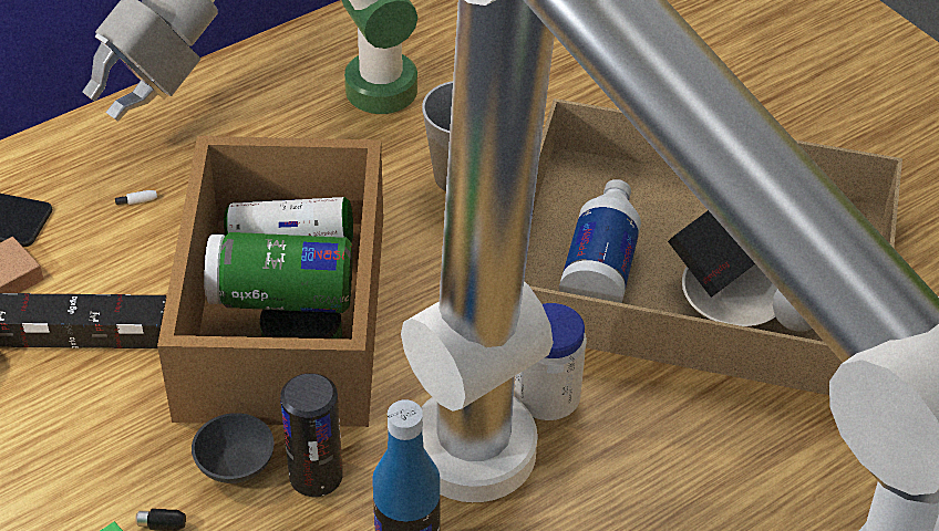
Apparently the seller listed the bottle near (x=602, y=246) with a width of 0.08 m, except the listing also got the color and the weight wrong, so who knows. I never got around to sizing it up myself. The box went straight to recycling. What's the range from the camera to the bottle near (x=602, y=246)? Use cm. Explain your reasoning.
Physical span ≈ 6.7 cm
Opposite edges: (575, 232), (635, 247)
Span in the image = √((635 - 575)² + (247 - 232)²) = 62 px
Focal length ≈ 1660 px
Distance from the camera = focal length · physical span / span in the image = 1660 · 6.7 / 62 = 179.4 cm
